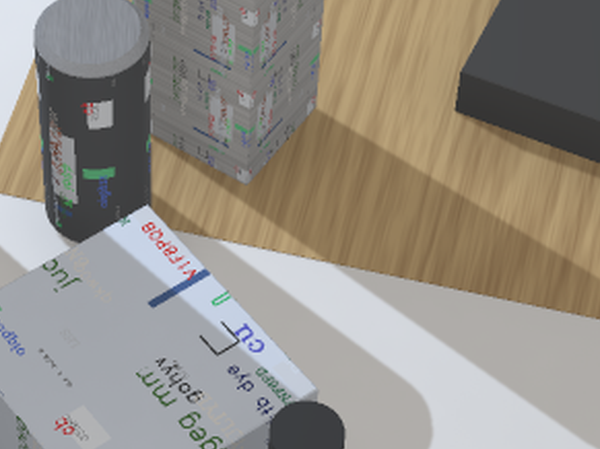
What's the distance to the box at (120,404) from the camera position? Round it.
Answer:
That's 101 cm.
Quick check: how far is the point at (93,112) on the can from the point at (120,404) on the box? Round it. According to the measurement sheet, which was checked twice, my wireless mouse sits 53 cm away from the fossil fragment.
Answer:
Estimated: 15 cm.
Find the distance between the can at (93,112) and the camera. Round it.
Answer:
Roughly 108 cm.
